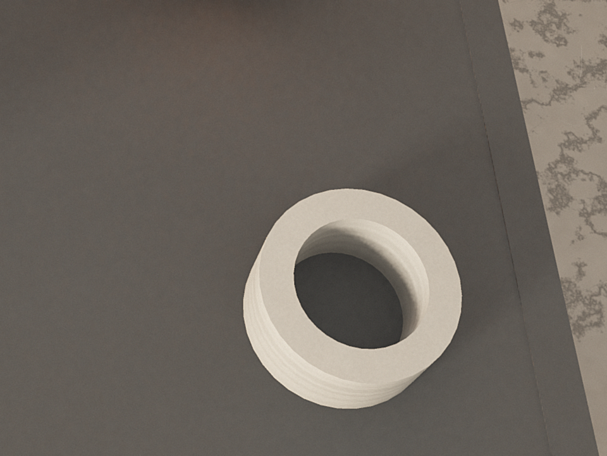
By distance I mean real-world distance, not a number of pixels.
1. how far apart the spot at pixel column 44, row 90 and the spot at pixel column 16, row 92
Approximately 0.7 centimetres.
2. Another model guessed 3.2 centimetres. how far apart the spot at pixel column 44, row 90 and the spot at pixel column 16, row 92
About 0.7 centimetres, straight-line.
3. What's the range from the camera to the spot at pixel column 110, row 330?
The camera is 24 centimetres from the spot at pixel column 110, row 330.
